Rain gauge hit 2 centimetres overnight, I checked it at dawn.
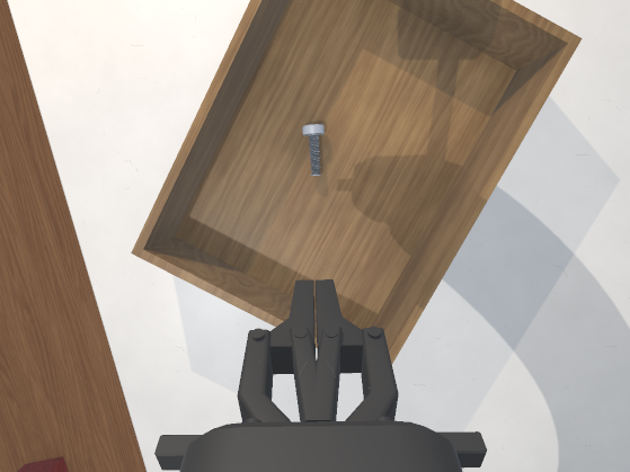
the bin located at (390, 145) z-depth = 36 centimetres
